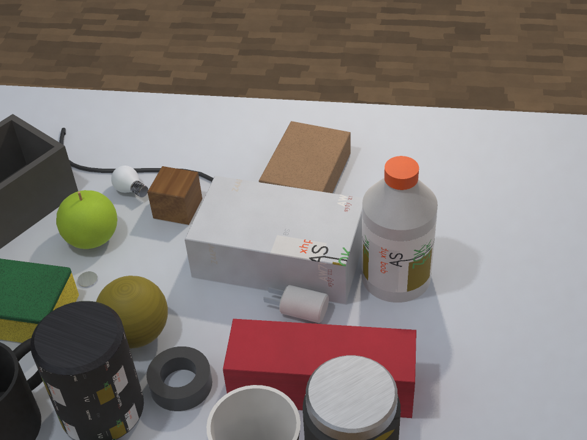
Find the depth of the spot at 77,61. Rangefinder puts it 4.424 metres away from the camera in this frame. 4.424 metres
